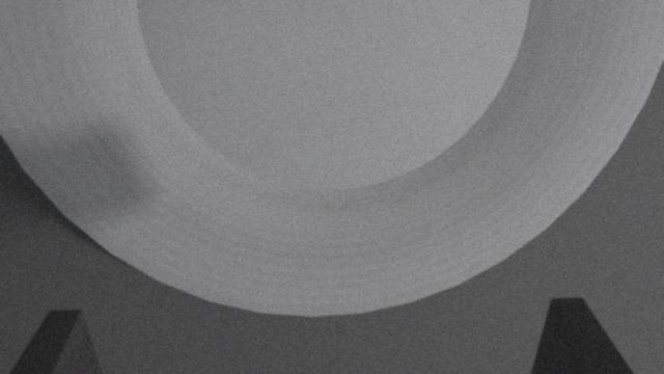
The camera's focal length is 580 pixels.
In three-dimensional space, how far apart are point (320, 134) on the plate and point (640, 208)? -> 13.4 cm.
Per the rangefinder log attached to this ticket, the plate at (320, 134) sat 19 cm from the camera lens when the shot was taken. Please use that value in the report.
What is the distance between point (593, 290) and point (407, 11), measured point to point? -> 14.5 cm.
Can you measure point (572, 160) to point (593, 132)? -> 1.2 cm.
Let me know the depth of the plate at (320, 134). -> 19 cm.
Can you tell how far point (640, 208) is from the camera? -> 22.8 cm.
